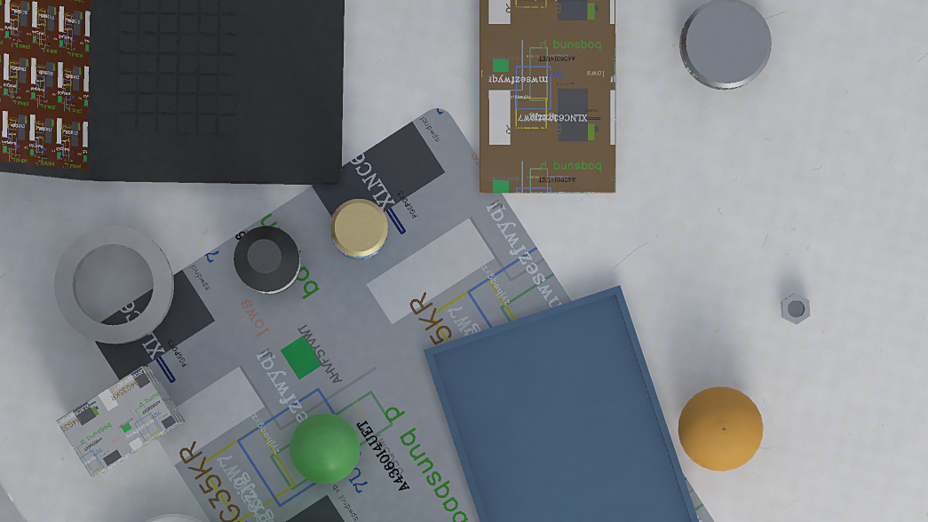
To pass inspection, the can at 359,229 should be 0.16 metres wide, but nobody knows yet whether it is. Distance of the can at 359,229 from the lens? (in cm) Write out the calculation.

True size: about 5.2 cm
Edges: (330, 229), (387, 229)
Size in the image = 387 - 330 = 57 px
Focal length: about 4350 px
Distance from the camera = focal length * true size / size in the image = 4350 * 5.2 / 57 = 396.8 cm
